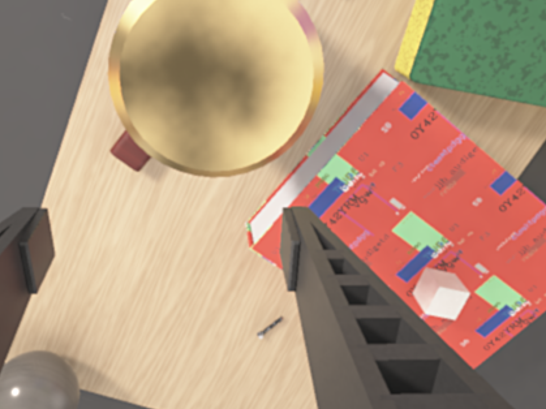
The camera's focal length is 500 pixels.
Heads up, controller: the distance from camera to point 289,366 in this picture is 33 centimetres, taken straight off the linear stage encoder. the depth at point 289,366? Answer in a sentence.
It's 33 centimetres.

